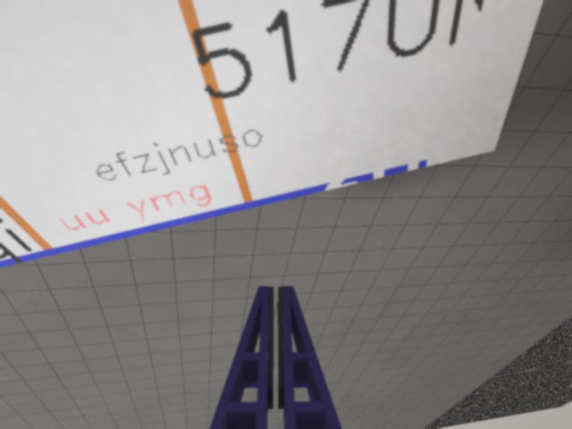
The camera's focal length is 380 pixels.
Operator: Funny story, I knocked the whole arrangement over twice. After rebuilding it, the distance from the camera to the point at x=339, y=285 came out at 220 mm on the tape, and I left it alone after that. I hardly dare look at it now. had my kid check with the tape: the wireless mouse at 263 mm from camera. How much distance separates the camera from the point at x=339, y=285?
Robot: 220 mm.
